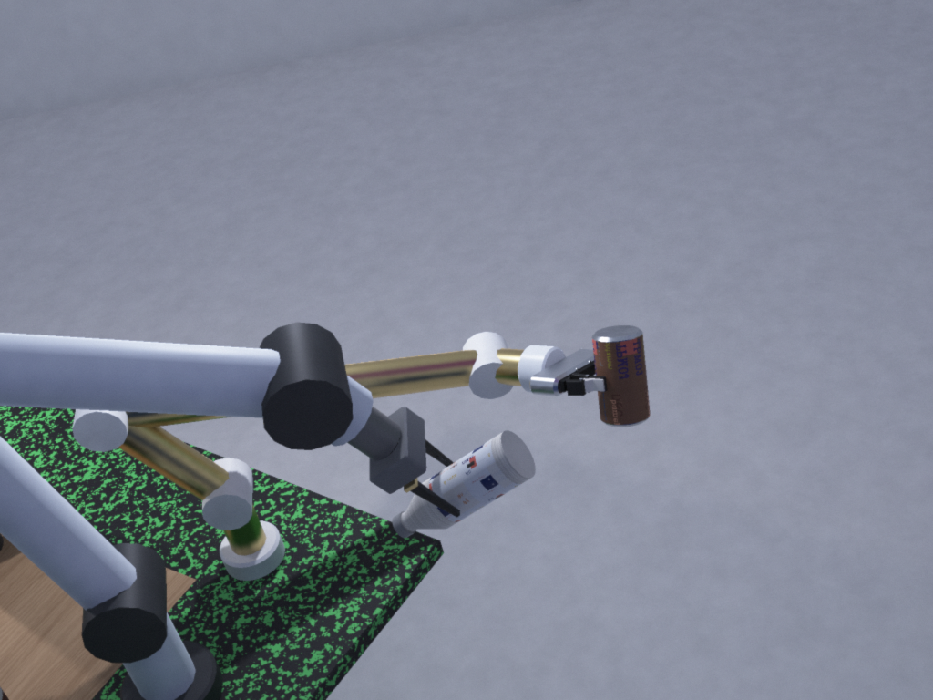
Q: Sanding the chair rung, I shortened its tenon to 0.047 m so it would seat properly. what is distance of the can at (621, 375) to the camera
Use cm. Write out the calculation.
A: Real size ≈ 13.1 cm
Edge pixels: (616, 325), (625, 425)
Size in the image = √((625 − 616)² + (425 − 325)²) = 100 px
Focal length ≈ 1270 px
Distance from the camera = focal length × real size ÷ size in the image = 1270 × 13.1 ÷ 100 = 166.4 cm
